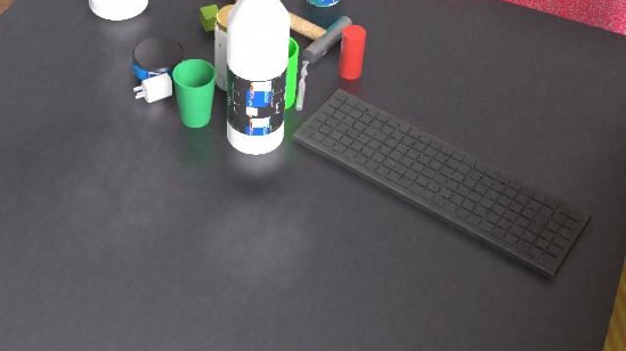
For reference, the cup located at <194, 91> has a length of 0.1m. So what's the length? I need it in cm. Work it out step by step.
Real size ≈ 10.0 cm (given)
No estimate is needed, so the answer is 10.0 cm.
